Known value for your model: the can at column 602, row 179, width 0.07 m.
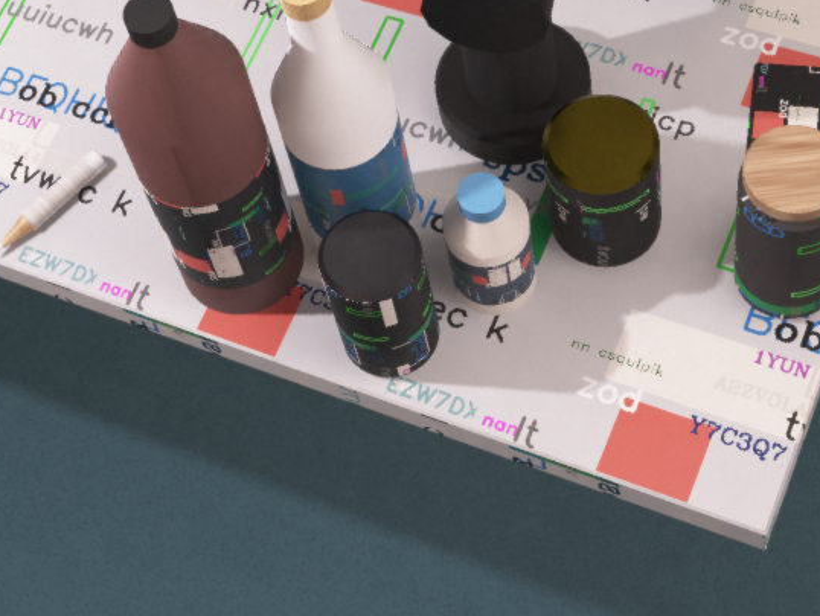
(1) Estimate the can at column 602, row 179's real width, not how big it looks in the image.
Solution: 0.07 m
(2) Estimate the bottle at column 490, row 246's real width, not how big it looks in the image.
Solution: 0.05 m
